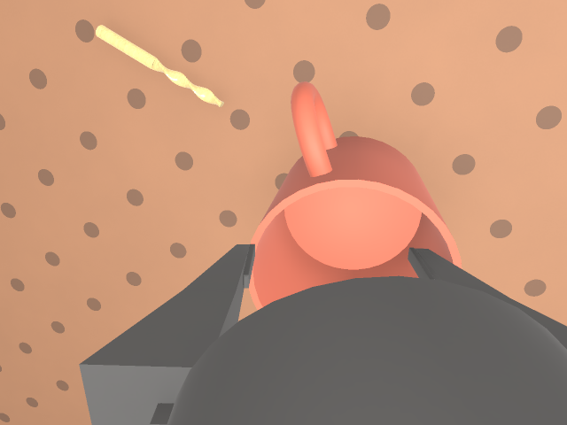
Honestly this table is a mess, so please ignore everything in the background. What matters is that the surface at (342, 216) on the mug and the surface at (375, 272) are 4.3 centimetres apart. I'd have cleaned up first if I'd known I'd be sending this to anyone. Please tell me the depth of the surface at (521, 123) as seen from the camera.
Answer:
22.2 centimetres
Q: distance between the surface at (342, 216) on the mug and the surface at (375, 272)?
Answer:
4.3 centimetres
